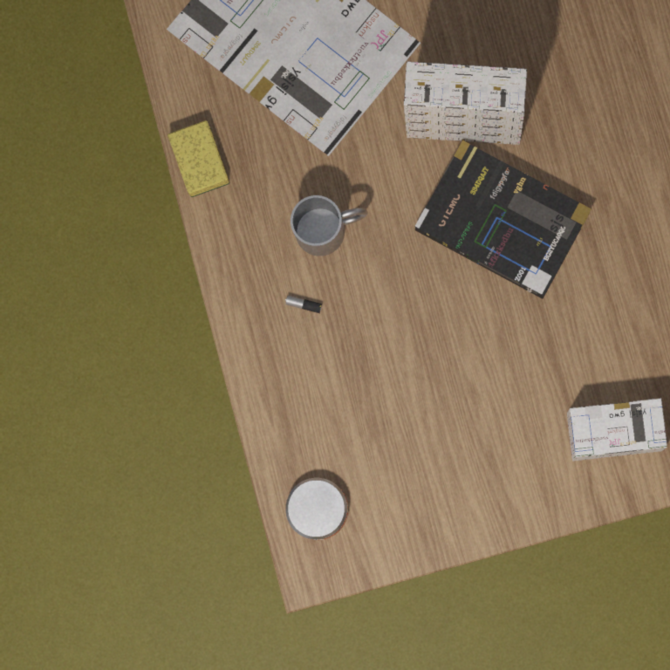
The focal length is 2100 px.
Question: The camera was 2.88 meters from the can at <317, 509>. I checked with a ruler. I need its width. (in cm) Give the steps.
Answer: Depth = 288.0 cm (given)
Edge pixels: (285, 509), (347, 509)
Span in the image = 347 - 285 = 62 px
Actual span = depth * span in the image / focal length = 288.0 * 62 / 2100 = 8.5 cm
